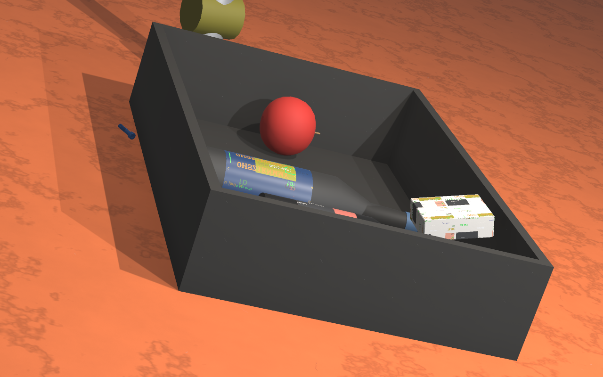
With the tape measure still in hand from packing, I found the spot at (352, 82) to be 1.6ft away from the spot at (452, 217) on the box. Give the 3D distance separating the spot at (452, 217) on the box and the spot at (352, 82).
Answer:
1.6ft
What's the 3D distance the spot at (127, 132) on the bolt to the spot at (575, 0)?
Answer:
7.7ft
